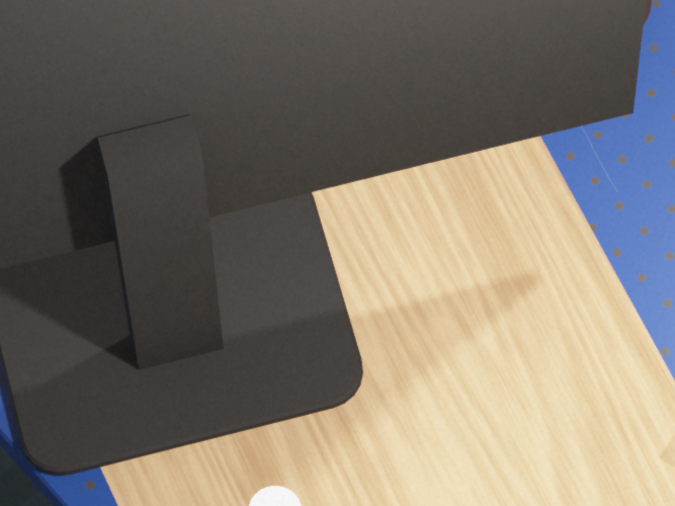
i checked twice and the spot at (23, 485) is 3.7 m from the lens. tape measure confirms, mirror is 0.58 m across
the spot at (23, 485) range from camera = 3.7 m.
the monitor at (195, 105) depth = 2.4 m.
